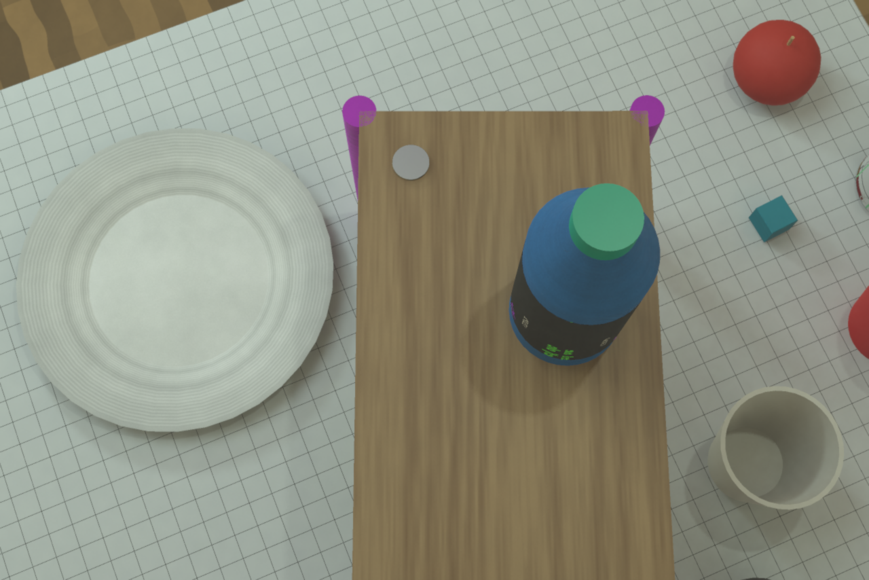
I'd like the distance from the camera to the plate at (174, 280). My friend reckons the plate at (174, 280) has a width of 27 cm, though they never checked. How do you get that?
Physical size ≈ 22.6 cm
Opposite edges: (16, 280), (332, 280)
Size in pixels = 332 − 16 = 316 px
Focal length ≈ 1140 px
Distance = focal length × physical size ÷ size in pixels = 1140 × 22.6 ÷ 316 = 81.5 cm
